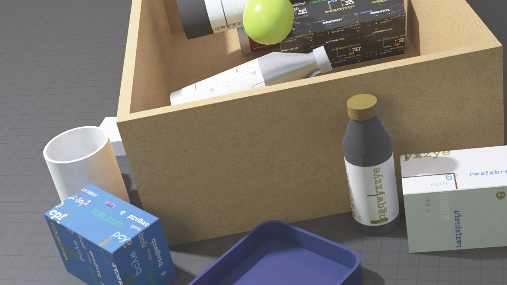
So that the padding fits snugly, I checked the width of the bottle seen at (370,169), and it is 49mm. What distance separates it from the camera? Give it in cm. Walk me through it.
Actual span ≈ 4.9 cm (as stated)
Edges: (346, 168), (394, 162)
Apparent span = √((394 - 346)² + (168 - 162)²) = 48 px
Focal length ≈ 800 px
Depth = focal length · actual span / apparent span = 800 · 4.9 / 48 = 81.7 cm
